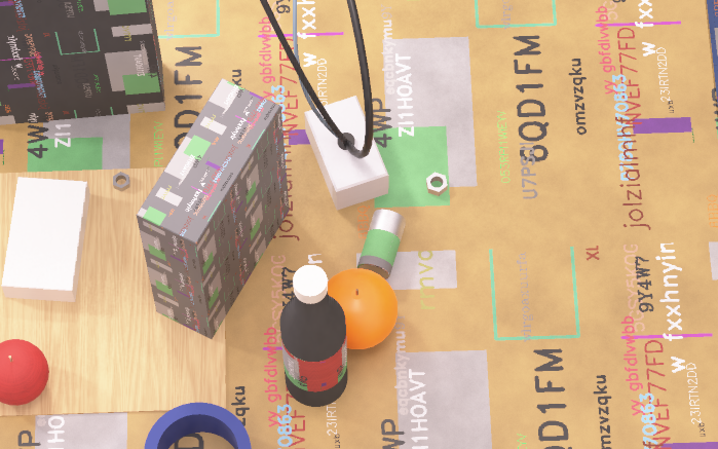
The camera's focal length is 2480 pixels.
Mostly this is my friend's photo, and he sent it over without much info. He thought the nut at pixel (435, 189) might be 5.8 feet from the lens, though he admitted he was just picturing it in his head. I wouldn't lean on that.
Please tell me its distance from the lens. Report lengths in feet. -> About 8 feet
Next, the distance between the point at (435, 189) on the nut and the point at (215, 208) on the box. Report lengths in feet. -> About 1 foot
